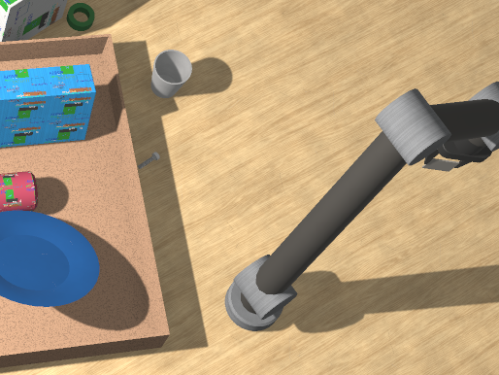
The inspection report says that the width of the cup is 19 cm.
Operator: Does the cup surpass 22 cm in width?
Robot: No.
